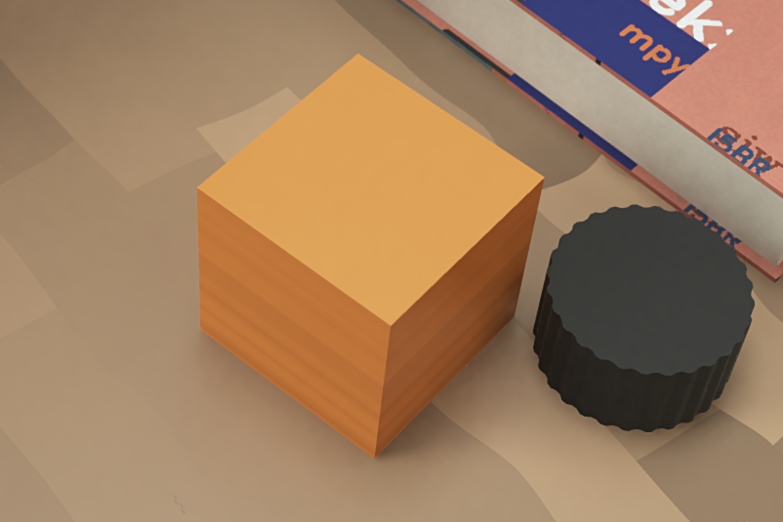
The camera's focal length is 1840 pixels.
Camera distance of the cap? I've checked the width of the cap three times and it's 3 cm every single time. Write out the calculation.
Physical span = 3.0 cm, as given
Endpoints: (541, 293), (742, 343)
Span in the image = √((742 - 541)² + (343 - 293)²) = 207 px
Distance = focal length · physical span / span in the image = 1840 · 3.0 / 207 = 26.7 cm
